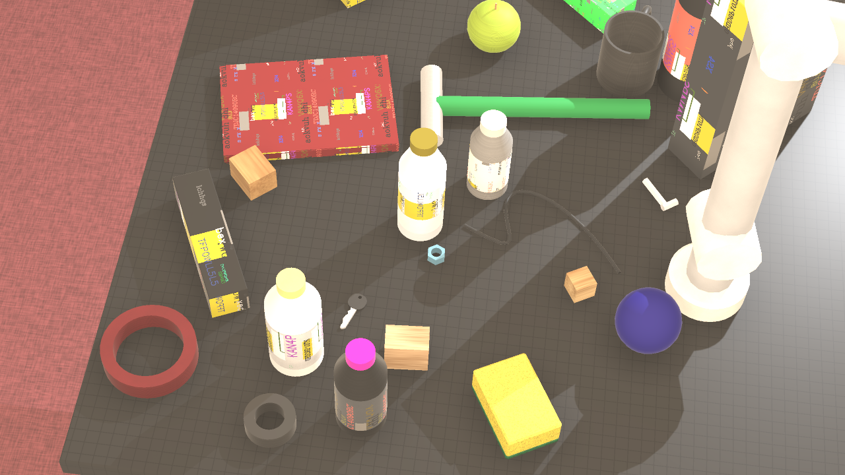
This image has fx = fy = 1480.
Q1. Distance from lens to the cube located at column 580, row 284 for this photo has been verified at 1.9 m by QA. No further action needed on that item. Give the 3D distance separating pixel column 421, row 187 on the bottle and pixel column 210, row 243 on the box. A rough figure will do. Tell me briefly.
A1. 0.3 m

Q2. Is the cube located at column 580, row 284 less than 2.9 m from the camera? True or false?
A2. true

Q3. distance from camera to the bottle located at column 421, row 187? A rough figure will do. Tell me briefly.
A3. It's 1.9 m away.

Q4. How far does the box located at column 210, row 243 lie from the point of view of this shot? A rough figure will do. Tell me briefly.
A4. The camera is 1.9 m from the box located at column 210, row 243.

